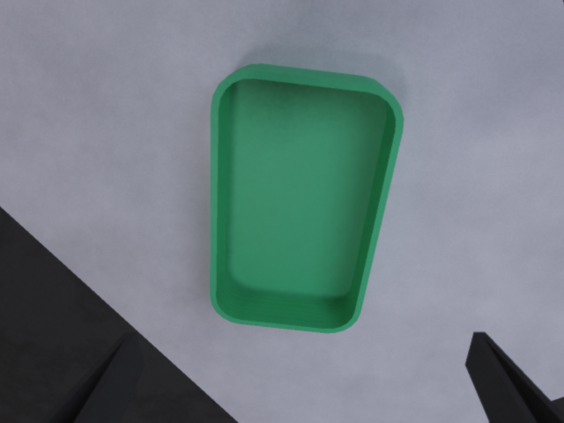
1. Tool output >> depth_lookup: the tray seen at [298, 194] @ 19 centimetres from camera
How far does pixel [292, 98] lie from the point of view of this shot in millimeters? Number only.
169
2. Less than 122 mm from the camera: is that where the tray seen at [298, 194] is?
No.
